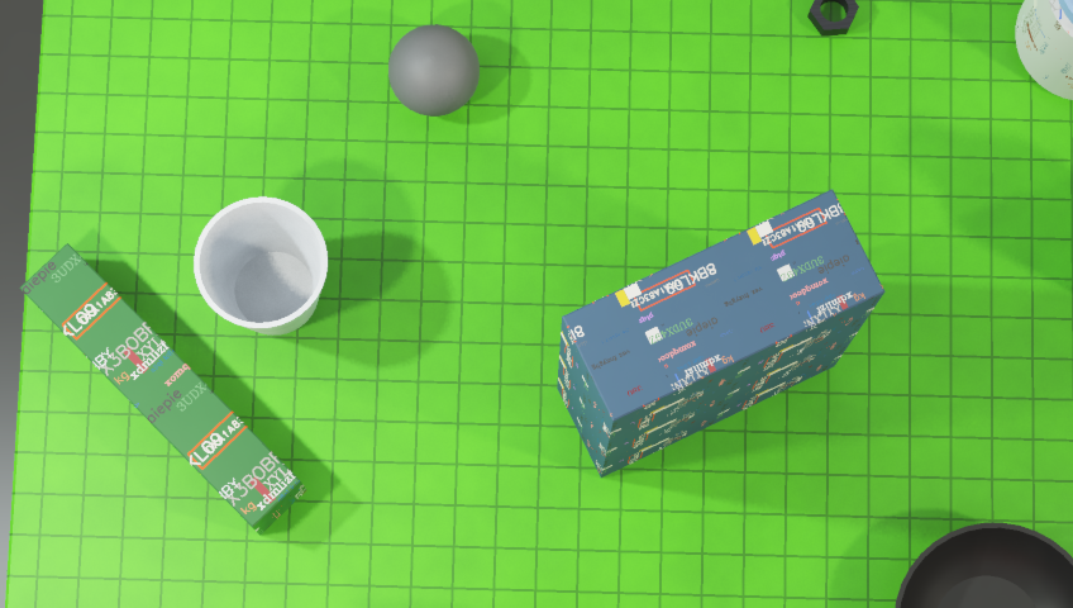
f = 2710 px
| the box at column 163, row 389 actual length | 20 centimetres |
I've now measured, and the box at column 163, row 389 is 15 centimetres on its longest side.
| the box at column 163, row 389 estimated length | 15 centimetres |
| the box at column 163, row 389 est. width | 3 centimetres |
